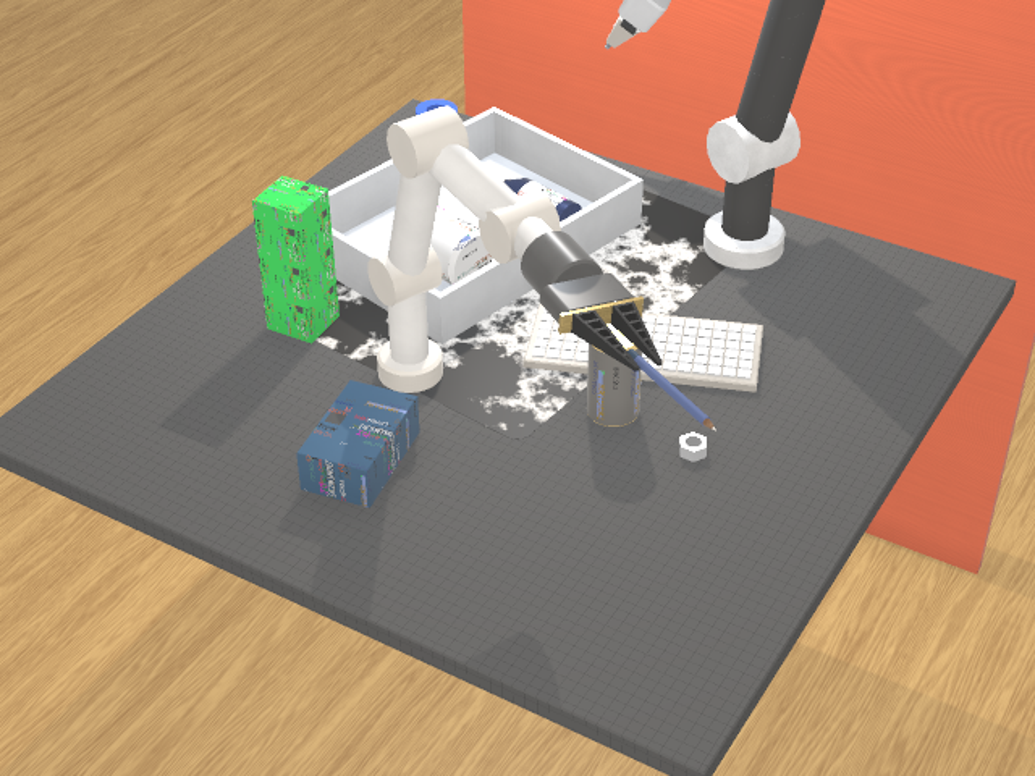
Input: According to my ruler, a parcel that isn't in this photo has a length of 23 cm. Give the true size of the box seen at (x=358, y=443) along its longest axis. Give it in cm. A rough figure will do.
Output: 16 cm.
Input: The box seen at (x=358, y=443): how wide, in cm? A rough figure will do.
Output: 10 cm.
